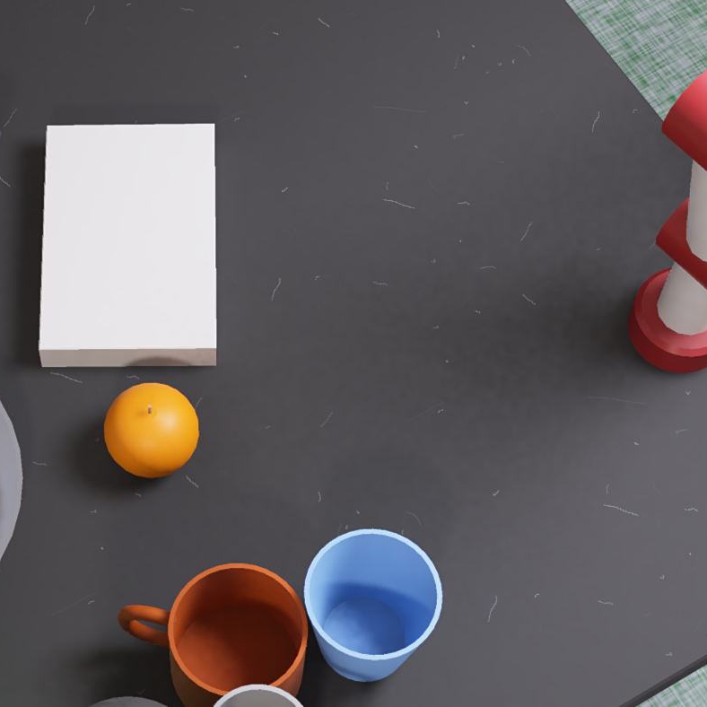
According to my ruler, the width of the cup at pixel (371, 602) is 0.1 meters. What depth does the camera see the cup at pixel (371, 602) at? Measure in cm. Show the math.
Real span = 10.0 cm (from the question)
Endpoints: (320, 647), (419, 548)
Span in pixels = √((419 − 320)² + (647 − 548)²) = 140 px
Focal length ≈ 2000 px
Distance = focal length × real span ÷ span in pixels = 2000 × 10.0 ÷ 140 = 142.9 cm
